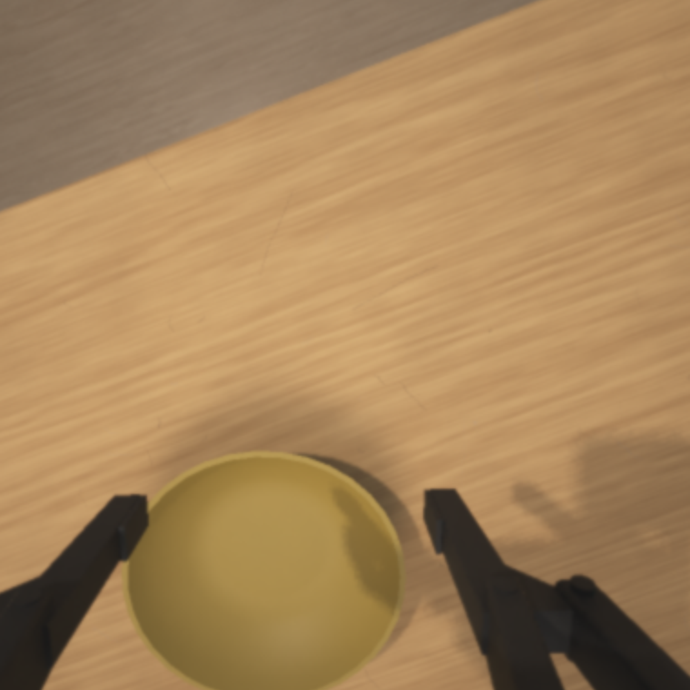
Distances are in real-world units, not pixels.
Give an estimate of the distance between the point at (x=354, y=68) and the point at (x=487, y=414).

0.956 metres

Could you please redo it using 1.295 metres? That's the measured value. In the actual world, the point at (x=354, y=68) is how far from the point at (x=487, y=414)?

1.295 metres

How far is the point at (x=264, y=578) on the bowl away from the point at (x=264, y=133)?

0.333 metres

